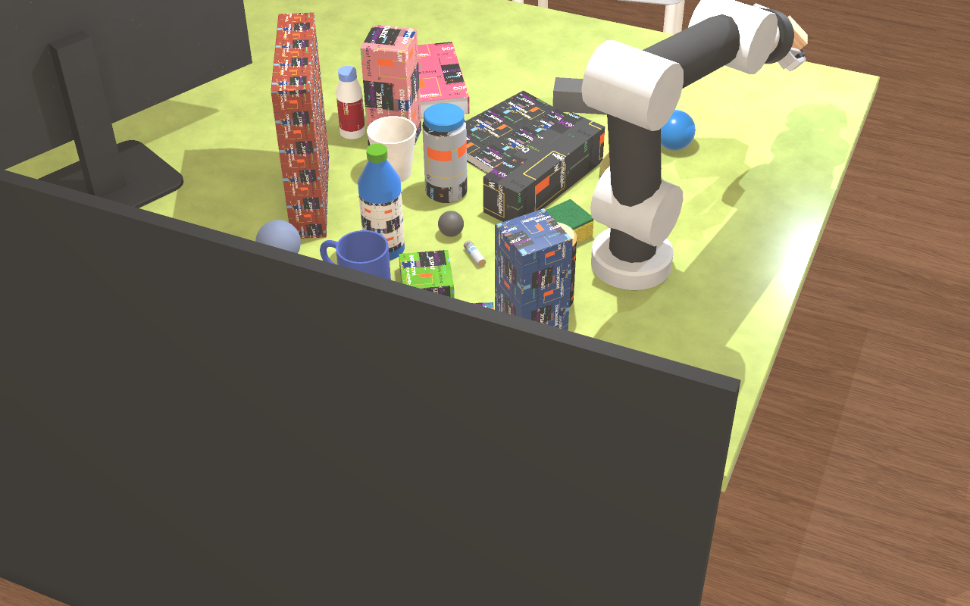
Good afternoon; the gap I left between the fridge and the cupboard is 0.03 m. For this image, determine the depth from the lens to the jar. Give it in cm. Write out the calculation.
Actual size ≈ 6.5 cm
Opposite edges: (424, 153), (466, 152)
Size in pixels = √((466 - 424)² + (153 - 152)²) = 42 px
Focal length ≈ 1280 px
Depth = focal length × actual size / size in pixels = 1280 × 6.5 / 42 = 198.1 cm
